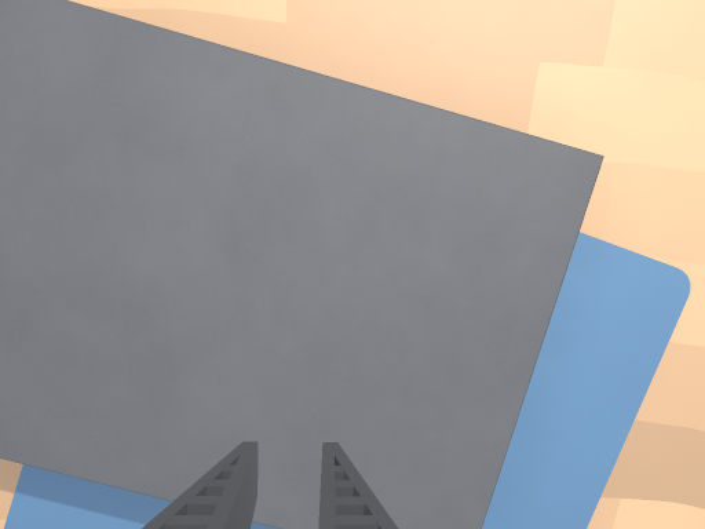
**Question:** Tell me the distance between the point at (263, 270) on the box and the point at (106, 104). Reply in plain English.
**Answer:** roughly 0.081 metres

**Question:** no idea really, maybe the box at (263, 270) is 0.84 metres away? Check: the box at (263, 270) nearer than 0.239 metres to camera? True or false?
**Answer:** True.

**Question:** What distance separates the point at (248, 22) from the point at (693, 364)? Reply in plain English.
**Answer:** I'd say 0.244 metres.

